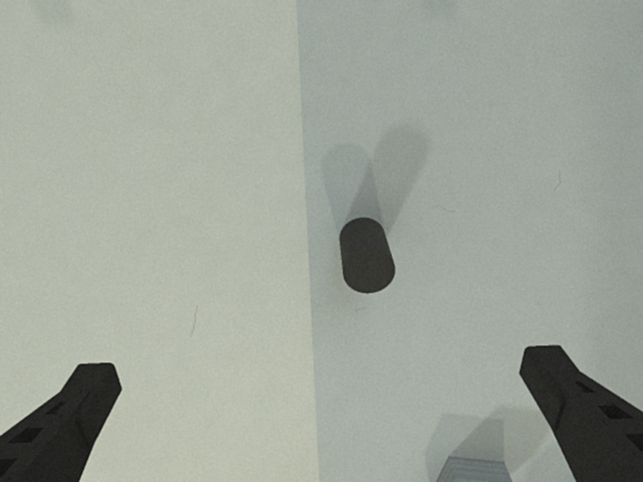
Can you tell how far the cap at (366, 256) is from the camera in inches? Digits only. 5.8
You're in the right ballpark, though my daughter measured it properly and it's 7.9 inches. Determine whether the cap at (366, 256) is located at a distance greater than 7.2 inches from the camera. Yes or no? Yes.
